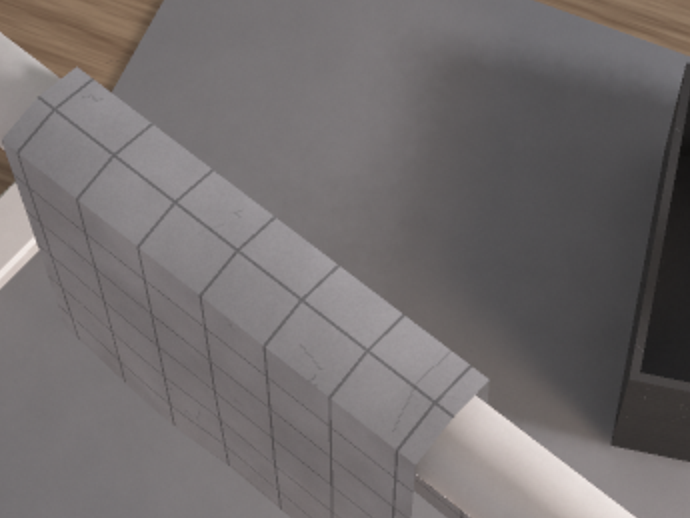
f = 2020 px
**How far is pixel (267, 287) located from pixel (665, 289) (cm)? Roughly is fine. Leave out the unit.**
41

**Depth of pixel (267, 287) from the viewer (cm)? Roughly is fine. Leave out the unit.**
55

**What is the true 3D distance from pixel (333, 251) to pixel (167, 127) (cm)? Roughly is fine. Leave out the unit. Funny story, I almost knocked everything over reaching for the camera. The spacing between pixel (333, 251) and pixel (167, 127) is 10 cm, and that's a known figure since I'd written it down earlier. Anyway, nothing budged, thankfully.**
10

